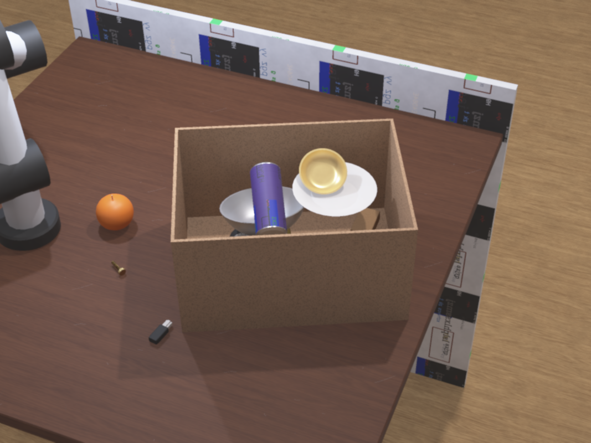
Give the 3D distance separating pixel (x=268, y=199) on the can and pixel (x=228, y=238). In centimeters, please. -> ~11 cm
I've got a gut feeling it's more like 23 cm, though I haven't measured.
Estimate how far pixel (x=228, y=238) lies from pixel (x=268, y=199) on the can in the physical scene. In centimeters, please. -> Approximately 11 cm.
